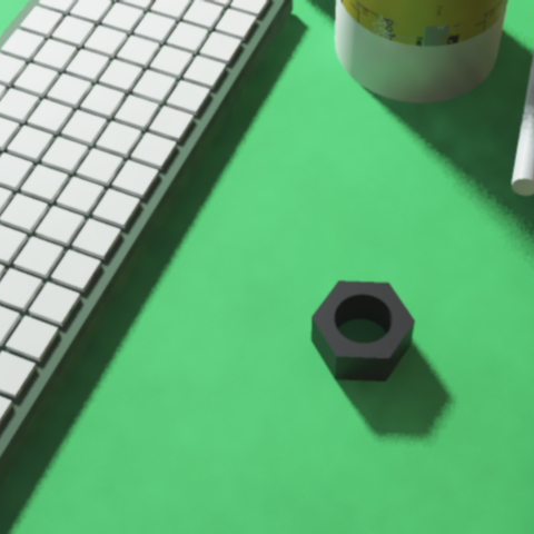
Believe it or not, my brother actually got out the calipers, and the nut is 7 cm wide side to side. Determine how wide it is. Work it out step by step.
Real size = 7.0 cm (from the question)
Answer: 7.0 cm
